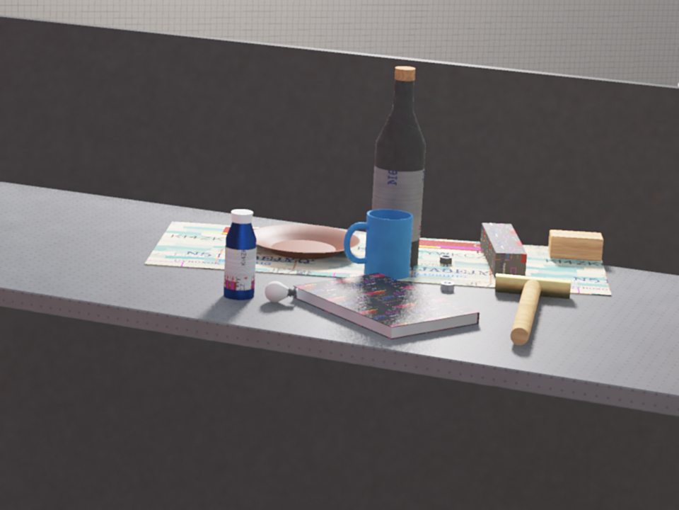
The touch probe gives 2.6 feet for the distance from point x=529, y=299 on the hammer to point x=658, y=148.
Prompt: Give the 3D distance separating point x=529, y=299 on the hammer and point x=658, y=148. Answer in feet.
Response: 2.6 feet

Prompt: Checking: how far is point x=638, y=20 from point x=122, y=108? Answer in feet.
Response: 11.1 feet

